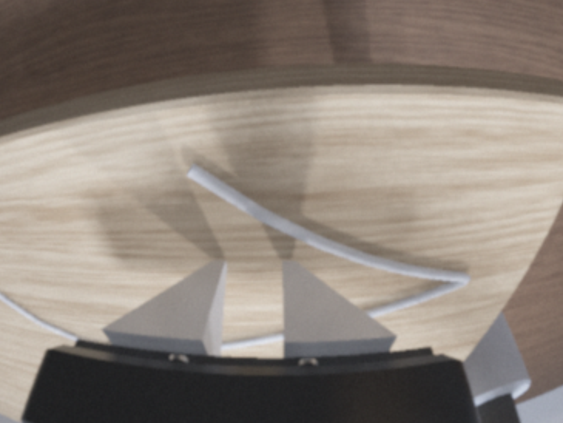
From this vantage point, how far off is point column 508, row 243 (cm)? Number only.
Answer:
12.2
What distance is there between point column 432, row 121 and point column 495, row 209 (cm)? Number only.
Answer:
5.1
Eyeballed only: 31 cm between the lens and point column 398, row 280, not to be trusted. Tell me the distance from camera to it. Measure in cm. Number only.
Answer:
13.4
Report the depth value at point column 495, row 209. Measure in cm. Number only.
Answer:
11
